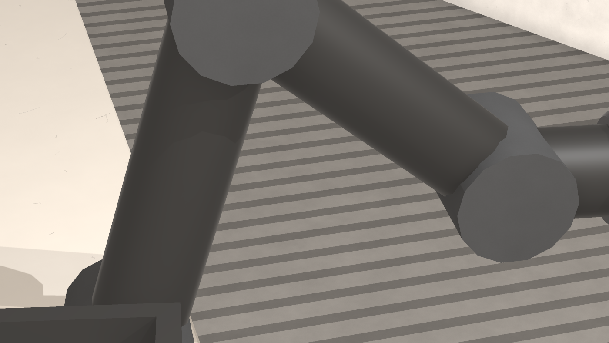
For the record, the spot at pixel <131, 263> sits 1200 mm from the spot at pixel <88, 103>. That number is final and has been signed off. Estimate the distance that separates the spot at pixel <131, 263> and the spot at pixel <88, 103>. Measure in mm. It's 1200 mm.
